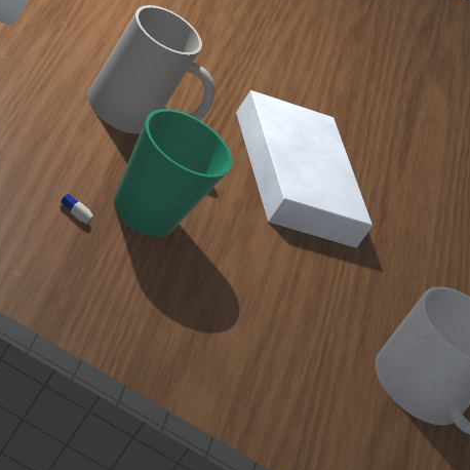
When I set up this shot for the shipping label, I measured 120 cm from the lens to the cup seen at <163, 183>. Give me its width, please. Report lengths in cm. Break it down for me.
Distance ~ 120.0 cm (given)
Edges: (136, 144), (197, 203)
Apparent size = sqrt((197 - 136)**2 + (203 - 144)**2) = 85 px
Focal length ~ 1780 px
Real size = distance * apparent size / focal length = 120.0 * 85 / 1780 = 5.7 cm
